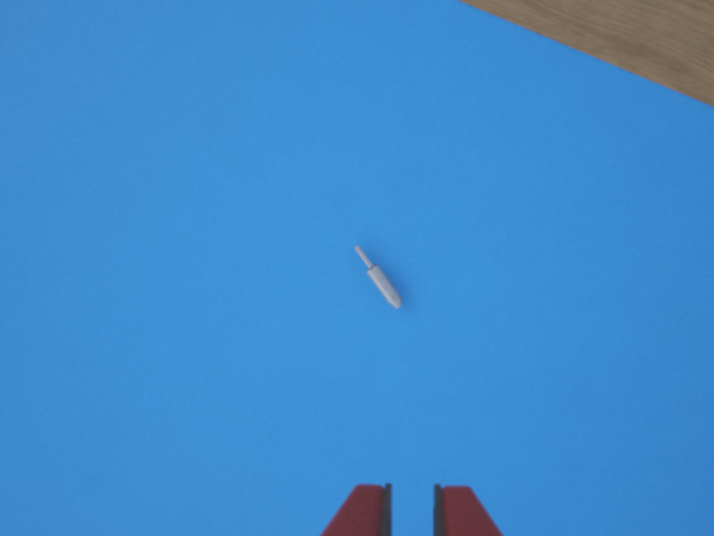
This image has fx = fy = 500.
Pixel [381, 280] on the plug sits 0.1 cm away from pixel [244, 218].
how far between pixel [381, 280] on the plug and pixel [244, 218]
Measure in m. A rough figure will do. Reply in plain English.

That 0.1 cm doesn't fit this picture. I'd estimate 0.1 m.

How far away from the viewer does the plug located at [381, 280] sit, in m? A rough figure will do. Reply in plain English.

It's 0.34 m away.

